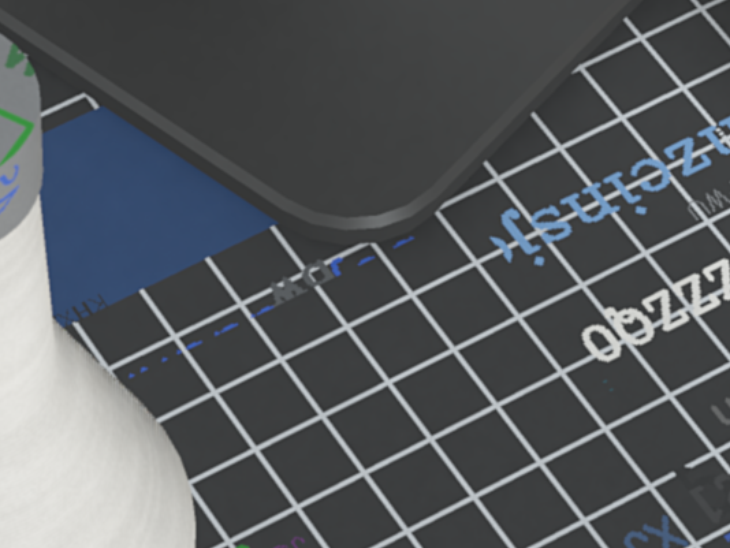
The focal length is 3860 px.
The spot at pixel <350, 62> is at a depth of 91.5 centimeters.
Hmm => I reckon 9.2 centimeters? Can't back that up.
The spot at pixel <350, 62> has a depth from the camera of 91.5 centimeters.
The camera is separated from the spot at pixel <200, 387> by 87.2 centimeters.
